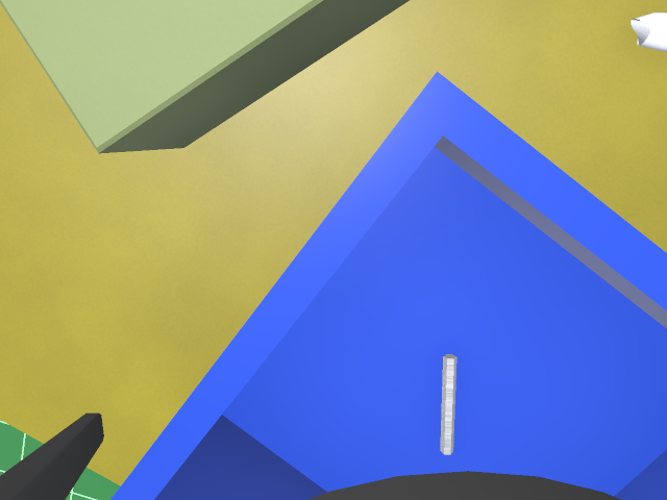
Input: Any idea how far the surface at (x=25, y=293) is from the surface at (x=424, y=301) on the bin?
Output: 134mm
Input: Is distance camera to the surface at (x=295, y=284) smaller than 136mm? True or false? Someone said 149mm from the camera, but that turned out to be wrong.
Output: true
